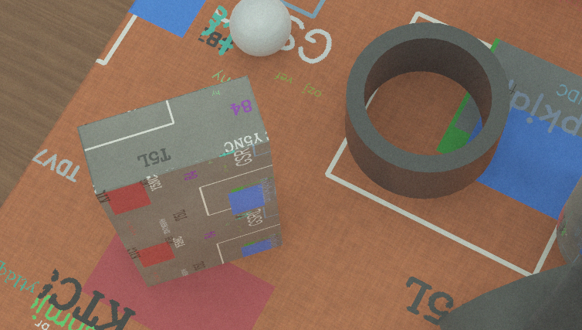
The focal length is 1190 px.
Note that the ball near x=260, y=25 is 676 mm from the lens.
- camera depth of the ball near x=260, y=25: 676 mm.
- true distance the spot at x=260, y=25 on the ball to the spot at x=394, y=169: 115 mm.
